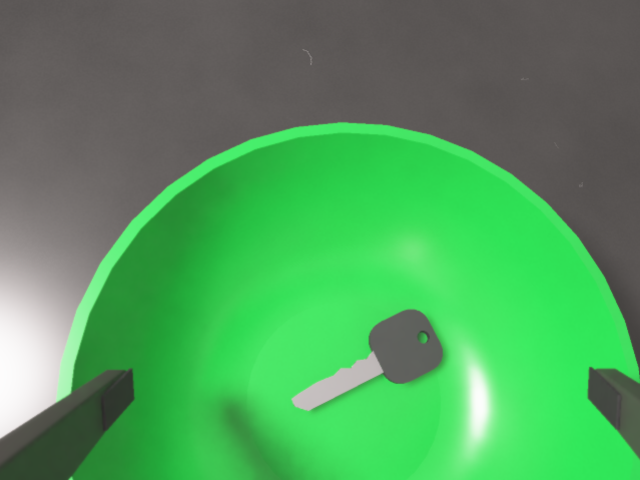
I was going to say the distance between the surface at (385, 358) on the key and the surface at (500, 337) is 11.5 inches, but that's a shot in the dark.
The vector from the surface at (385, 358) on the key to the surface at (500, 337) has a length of 1.4 inches.
